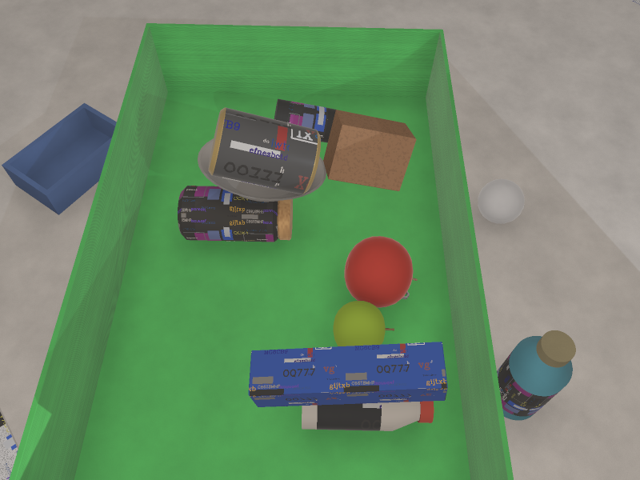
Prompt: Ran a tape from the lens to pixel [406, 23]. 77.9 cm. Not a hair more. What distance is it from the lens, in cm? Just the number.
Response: 77.9

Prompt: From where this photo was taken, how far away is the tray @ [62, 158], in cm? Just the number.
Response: 63.6

